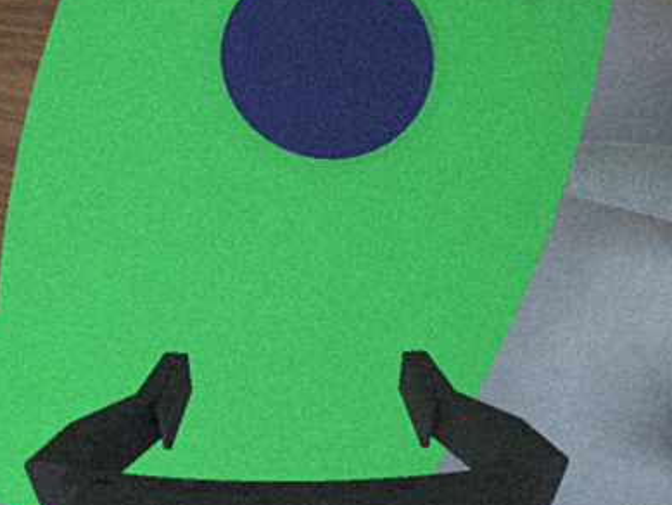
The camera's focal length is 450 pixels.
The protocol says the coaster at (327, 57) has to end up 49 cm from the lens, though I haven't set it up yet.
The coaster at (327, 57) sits 18 cm from the camera.
